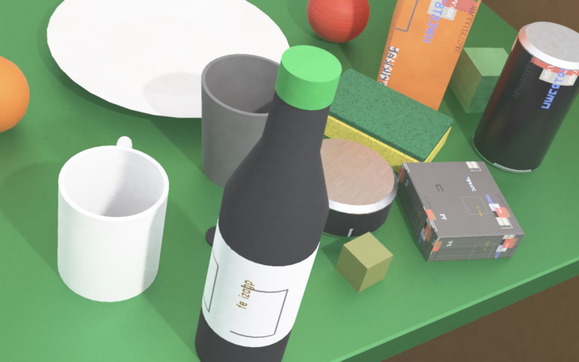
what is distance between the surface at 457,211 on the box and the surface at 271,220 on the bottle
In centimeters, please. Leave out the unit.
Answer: 25.6
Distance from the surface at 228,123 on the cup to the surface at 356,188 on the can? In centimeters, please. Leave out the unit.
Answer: 11.2
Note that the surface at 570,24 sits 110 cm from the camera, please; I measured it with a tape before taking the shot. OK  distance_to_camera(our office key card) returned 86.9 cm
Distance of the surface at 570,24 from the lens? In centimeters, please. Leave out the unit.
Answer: 110
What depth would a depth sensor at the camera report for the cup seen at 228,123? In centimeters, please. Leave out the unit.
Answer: 63.1
